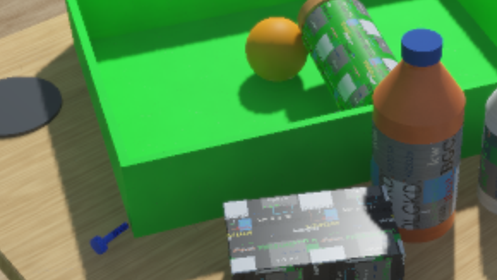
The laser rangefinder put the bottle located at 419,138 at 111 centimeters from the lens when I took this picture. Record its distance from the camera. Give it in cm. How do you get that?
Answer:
Depth ~ 111.0 cm (your figure)
There's nothing to calculate: the depth is 111.0 cm.
